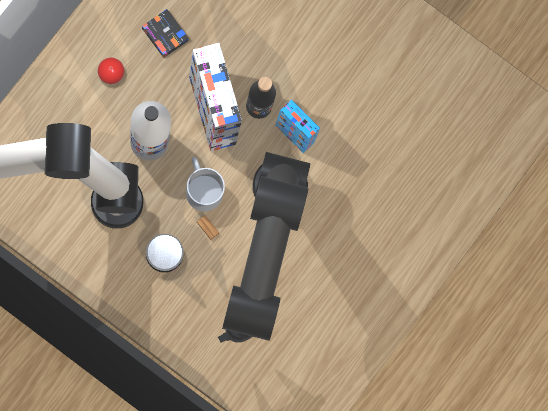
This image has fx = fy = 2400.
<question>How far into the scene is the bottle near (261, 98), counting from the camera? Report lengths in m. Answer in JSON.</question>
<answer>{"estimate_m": 5.4}</answer>
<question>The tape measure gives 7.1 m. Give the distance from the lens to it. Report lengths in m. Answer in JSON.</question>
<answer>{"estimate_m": 7.1}</answer>
